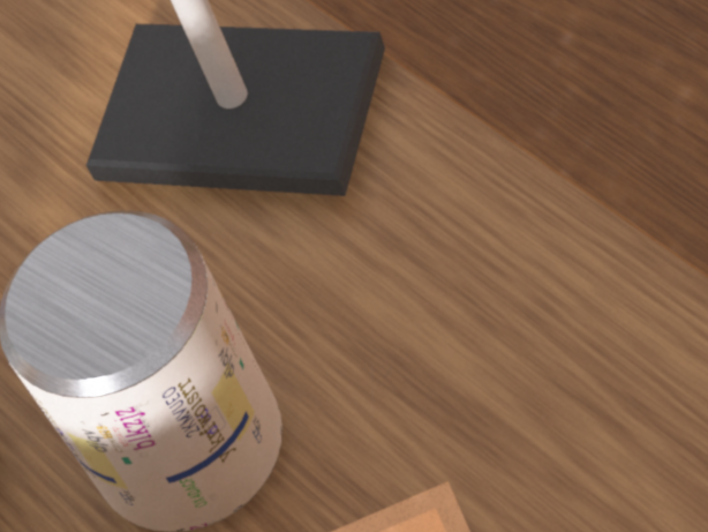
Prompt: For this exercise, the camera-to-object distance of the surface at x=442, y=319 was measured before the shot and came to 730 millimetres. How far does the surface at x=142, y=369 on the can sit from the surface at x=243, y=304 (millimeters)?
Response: About 129 millimetres

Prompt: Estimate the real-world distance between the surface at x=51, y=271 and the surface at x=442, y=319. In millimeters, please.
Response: About 148 millimetres

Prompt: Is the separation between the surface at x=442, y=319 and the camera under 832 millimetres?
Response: Yep

